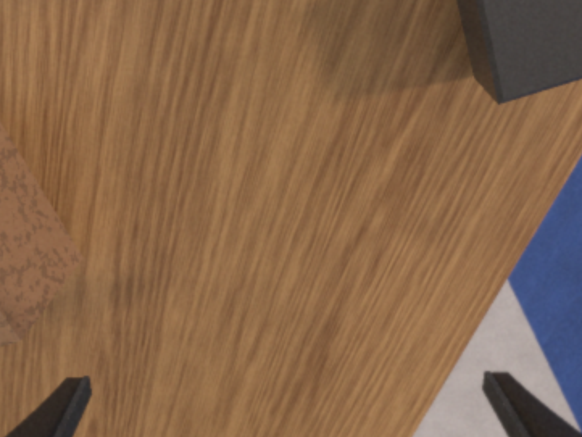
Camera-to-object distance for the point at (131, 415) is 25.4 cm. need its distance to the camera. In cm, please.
25.4 cm

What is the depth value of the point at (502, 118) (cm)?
17.7 cm

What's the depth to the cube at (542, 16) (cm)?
13.4 cm

